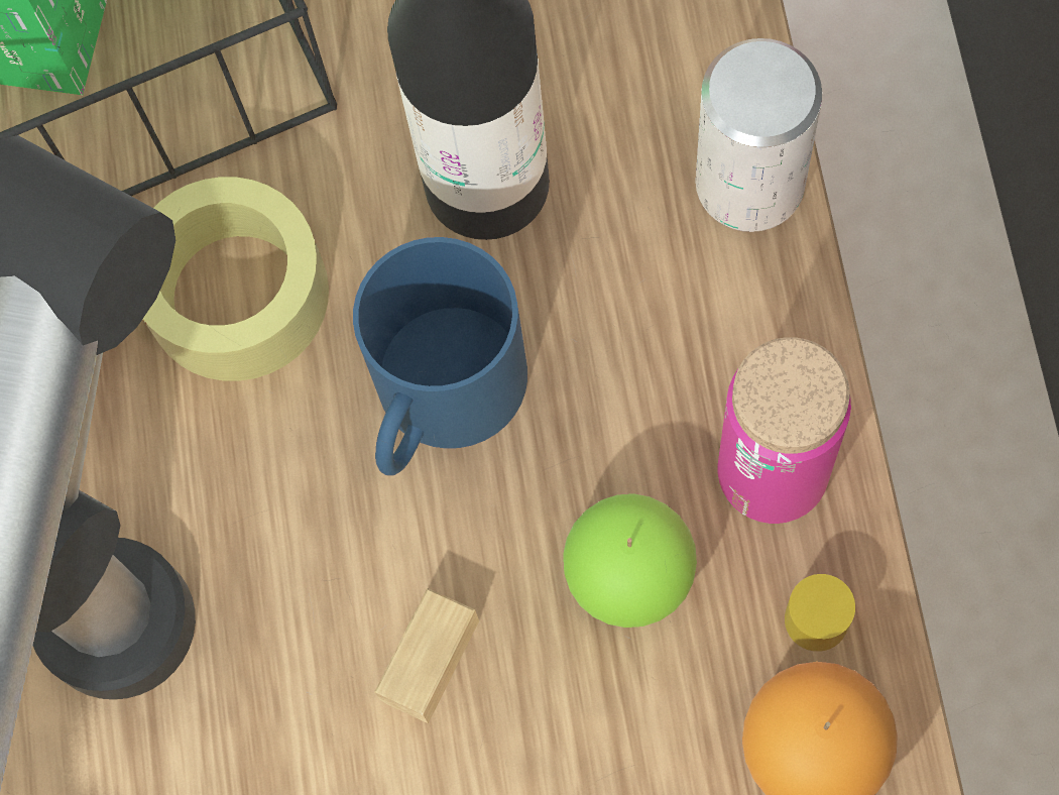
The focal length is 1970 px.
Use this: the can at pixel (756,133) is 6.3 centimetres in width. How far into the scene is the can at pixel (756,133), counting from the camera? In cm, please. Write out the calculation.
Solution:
True span = 6.3 cm (as stated)
Endpoints: (699, 131), (814, 139)
Apparent span = sqrt((814 - 699)^2 + (139 - 131)^2) = 115 px
Depth = focal length * true span / apparent span = 1970 * 6.3 / 115 = 107.9 cm
